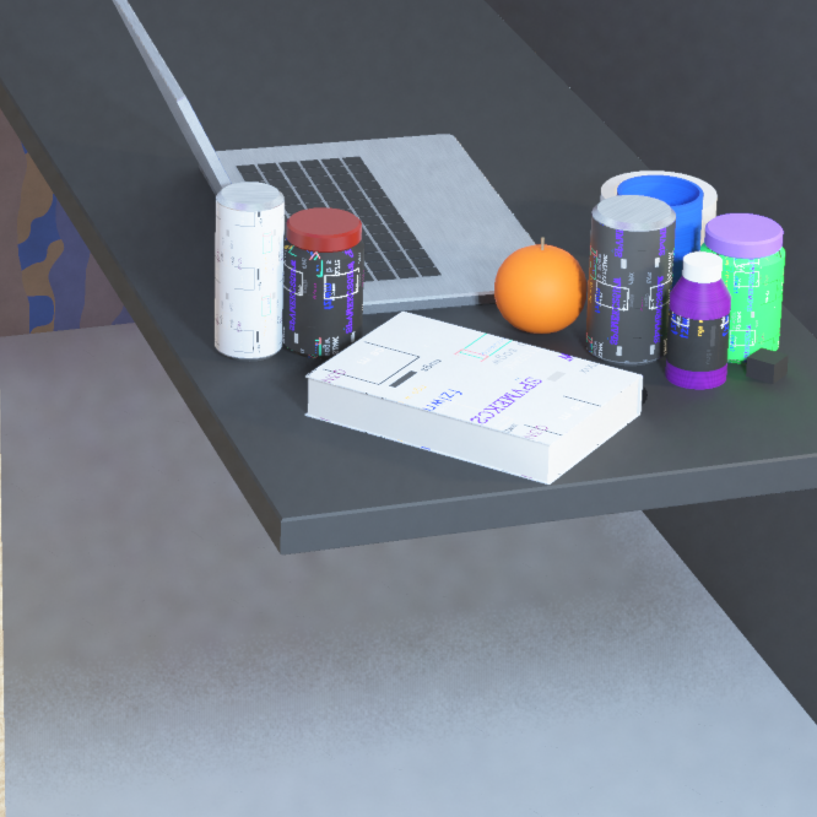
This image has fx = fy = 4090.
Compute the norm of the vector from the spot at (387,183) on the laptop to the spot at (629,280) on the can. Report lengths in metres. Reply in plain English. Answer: Approximately 0.4 m.
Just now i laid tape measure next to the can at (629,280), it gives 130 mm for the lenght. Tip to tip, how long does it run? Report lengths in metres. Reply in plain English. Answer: It's 0.13 m long.
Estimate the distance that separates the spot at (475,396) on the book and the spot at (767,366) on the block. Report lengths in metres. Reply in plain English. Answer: I get 0.25 m.
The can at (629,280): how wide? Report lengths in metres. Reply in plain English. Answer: 0.06 m
